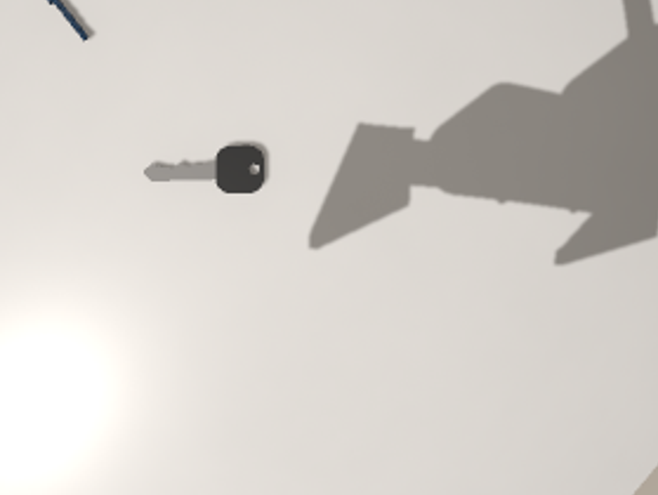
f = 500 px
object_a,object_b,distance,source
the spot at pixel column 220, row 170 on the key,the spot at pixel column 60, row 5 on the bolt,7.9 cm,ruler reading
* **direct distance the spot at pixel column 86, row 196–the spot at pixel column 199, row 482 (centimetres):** 11.2
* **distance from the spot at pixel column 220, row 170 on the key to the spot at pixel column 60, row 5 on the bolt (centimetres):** 7.9
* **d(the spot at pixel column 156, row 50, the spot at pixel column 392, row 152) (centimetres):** 8.1
